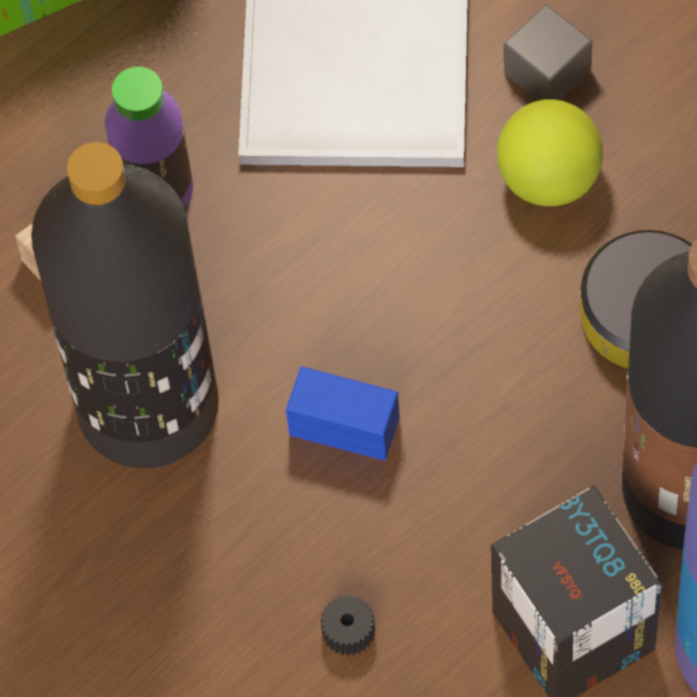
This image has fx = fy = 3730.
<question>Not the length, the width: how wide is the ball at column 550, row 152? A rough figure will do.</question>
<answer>Somewhere near 7 cm.</answer>
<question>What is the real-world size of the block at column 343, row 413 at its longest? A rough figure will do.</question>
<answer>7 cm end to end.</answer>
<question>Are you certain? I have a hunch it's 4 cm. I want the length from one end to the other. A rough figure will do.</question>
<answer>I'd put the block at column 343, row 413 at 7 cm.</answer>
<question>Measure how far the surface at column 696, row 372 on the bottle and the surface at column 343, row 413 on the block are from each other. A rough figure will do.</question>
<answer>That's roughly 30 cm.</answer>
